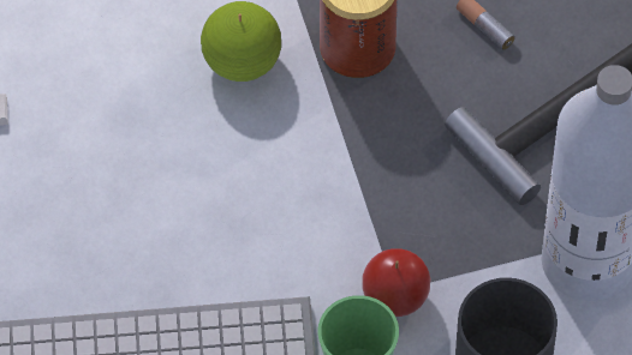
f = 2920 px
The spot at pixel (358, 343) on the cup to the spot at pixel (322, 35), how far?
My estimate is 0.32 m.
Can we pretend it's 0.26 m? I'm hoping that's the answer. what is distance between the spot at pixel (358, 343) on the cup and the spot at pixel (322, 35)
~0.32 m
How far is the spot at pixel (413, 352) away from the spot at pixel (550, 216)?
The distance is about 0.18 m.
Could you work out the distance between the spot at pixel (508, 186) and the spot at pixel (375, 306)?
It's about 0.21 m.
